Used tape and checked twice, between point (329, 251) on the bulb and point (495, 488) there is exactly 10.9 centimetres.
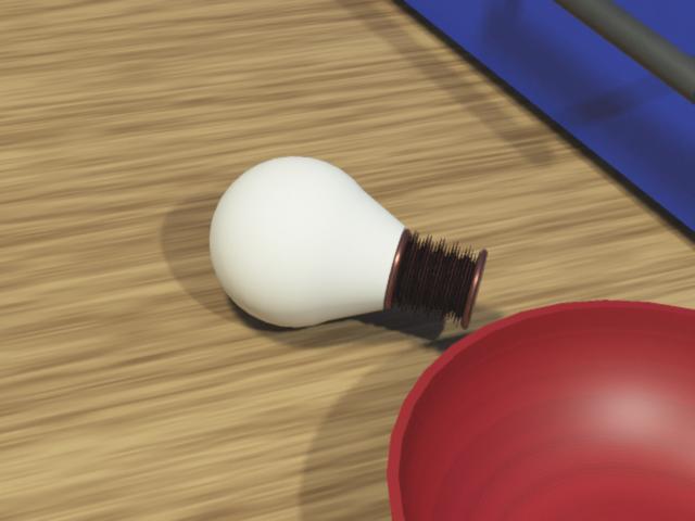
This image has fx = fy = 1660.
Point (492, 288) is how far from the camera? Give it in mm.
The camera is 707 mm from point (492, 288).
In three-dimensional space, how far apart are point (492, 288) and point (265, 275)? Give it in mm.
Straight line: 121 mm.
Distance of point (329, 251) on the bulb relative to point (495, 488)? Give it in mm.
The stated value is 109 mm.
